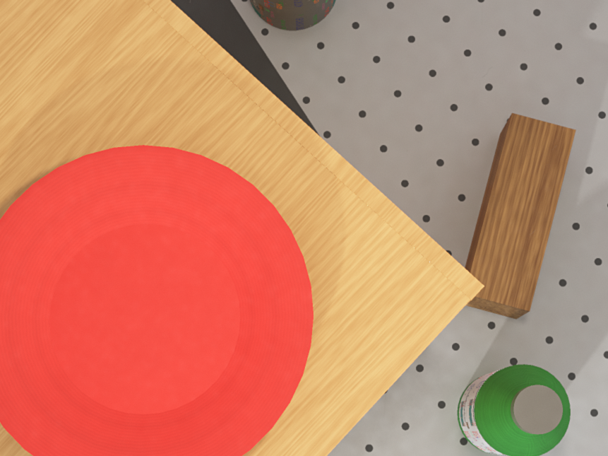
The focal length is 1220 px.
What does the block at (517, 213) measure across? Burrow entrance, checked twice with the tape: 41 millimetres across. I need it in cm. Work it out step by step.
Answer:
Depth ~ 87.9 cm
Edge pixels: (480, 207), (551, 225)
Span in pixels = sqrt((551 - 480)**2 + (225 - 207)**2) = 73 px
Physical span = depth * span in pixels / focal length = 87.9 * 73 / 1220 = 5.3 cm
